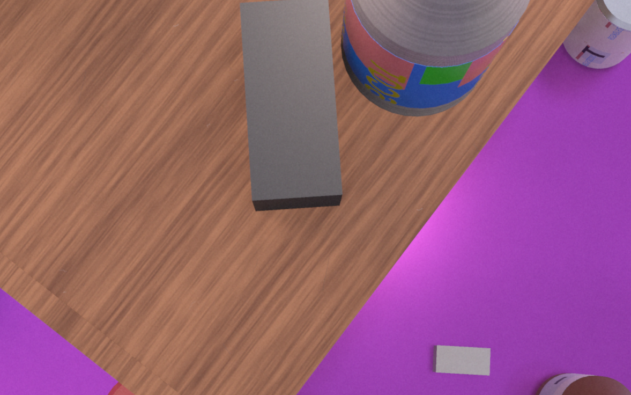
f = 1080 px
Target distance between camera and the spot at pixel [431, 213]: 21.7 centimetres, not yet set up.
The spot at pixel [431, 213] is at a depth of 42 centimetres.
